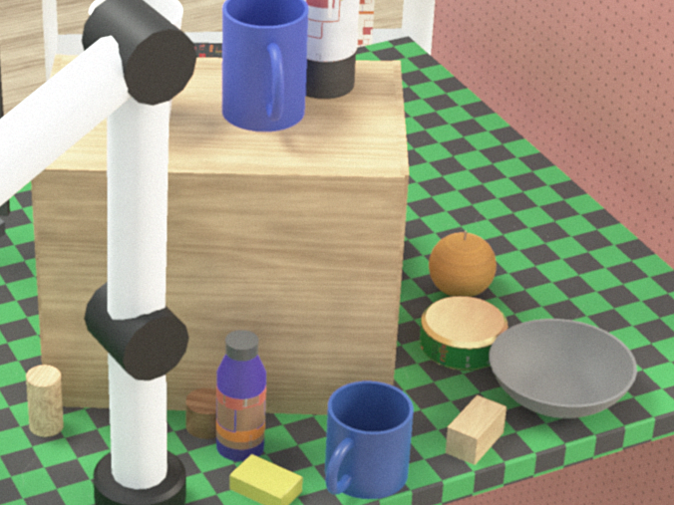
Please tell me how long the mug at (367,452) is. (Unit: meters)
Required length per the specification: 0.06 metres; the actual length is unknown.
0.11 metres
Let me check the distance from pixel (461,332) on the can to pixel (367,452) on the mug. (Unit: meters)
0.23 metres
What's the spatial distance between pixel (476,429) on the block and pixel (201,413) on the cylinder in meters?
0.25 metres
